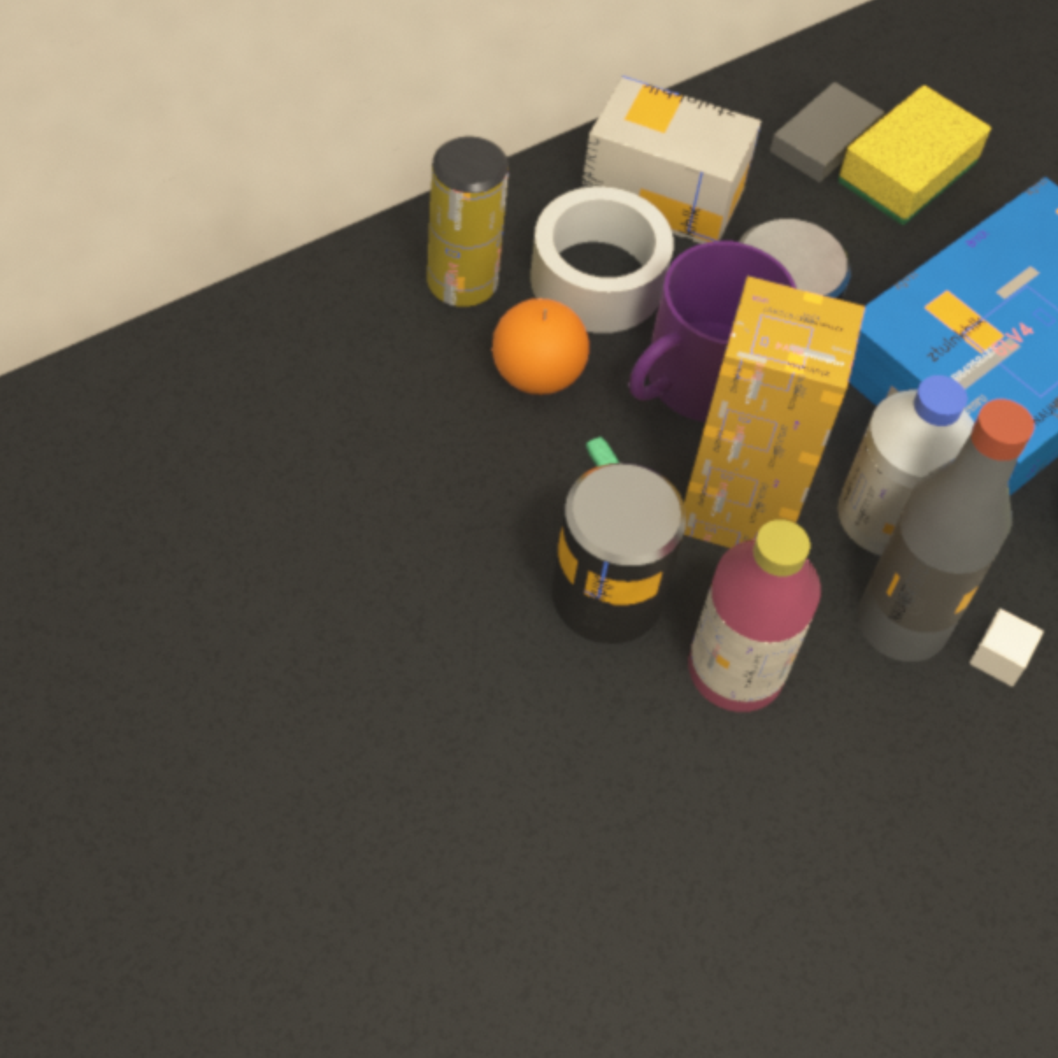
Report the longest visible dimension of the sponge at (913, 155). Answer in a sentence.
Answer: The overall length of the sponge at (913, 155) works out to 109 millimeters.
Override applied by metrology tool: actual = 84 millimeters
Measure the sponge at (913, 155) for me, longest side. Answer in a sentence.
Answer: The overall length of the sponge at (913, 155) works out to 84 millimeters.
